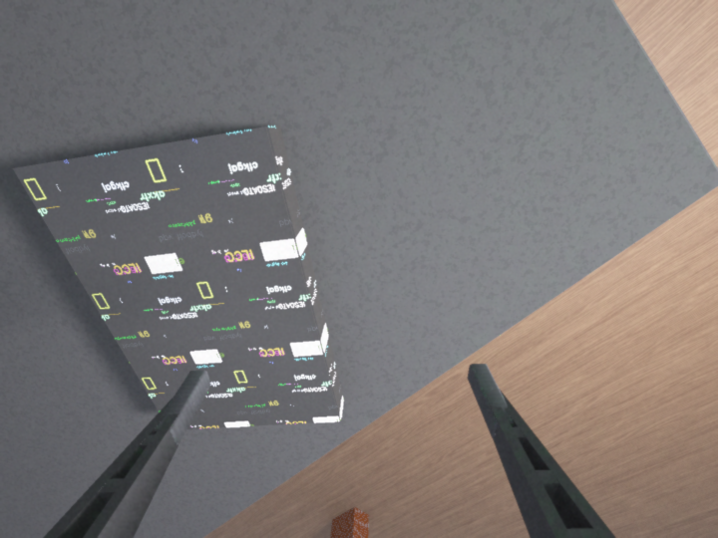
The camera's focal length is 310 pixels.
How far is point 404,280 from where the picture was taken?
approx. 21.9 cm

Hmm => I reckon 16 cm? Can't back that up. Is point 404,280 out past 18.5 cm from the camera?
yes

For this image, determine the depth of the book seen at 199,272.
approx. 19.9 cm

